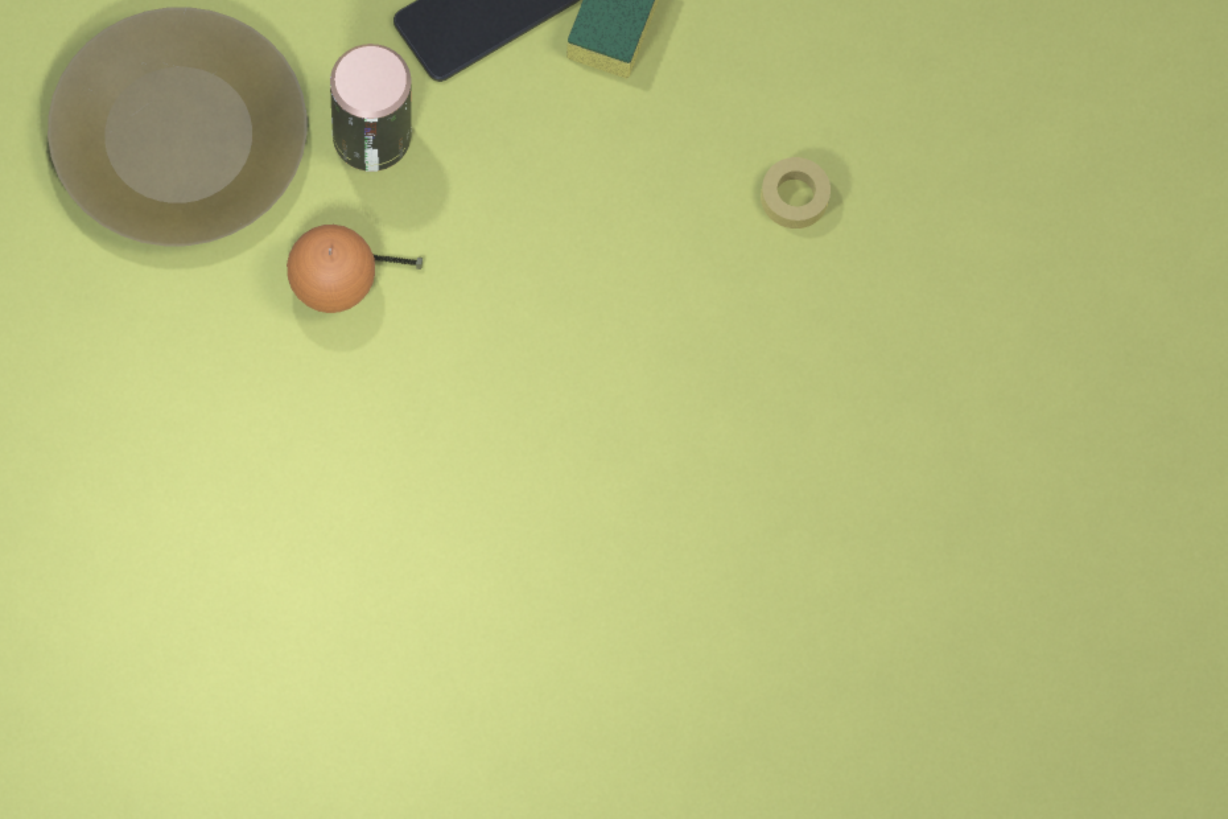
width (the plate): 0.21 metres
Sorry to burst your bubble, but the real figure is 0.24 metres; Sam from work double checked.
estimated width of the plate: 0.24 metres
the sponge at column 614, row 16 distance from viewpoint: 3.94 metres
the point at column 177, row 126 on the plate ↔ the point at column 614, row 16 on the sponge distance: 0.42 metres
